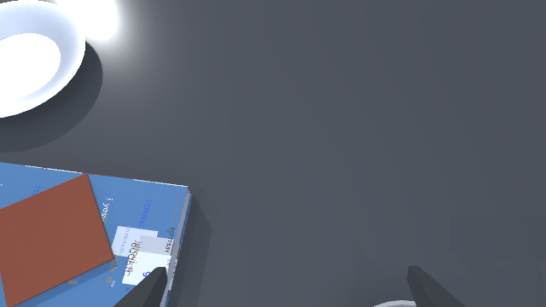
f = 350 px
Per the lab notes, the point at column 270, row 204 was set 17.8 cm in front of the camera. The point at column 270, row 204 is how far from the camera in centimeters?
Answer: 17.8
